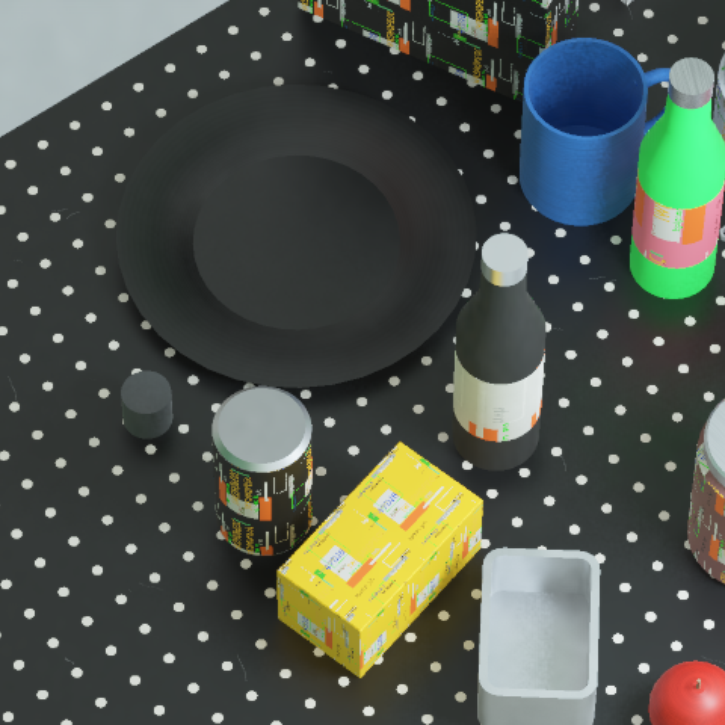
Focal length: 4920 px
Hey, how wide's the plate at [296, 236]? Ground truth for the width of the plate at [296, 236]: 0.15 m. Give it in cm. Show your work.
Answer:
Physical span ≈ 15.0 cm, as given
No estimate is needed, so the answer is 15.0 cm.
